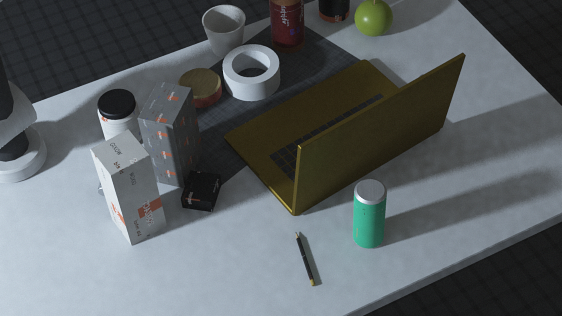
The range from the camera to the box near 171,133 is 5.1 feet.
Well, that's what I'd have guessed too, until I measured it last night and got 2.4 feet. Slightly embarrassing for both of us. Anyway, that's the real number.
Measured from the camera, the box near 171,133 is 2.4 feet away.
